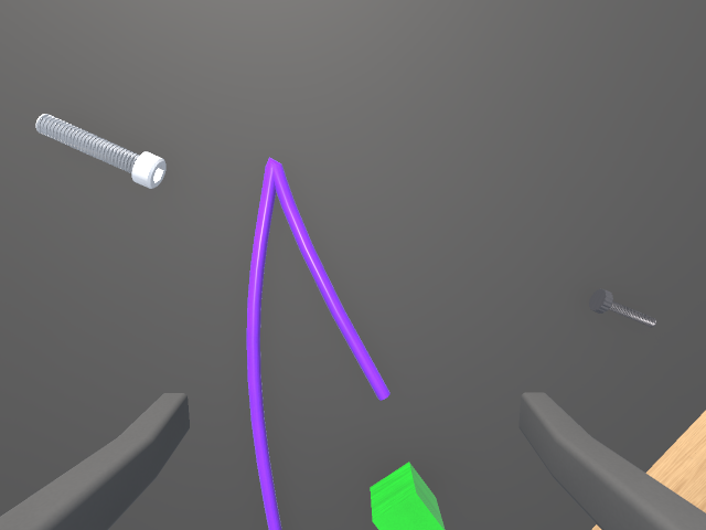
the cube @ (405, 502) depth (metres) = 0.213
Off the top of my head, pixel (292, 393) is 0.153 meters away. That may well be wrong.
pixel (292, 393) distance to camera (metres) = 0.232
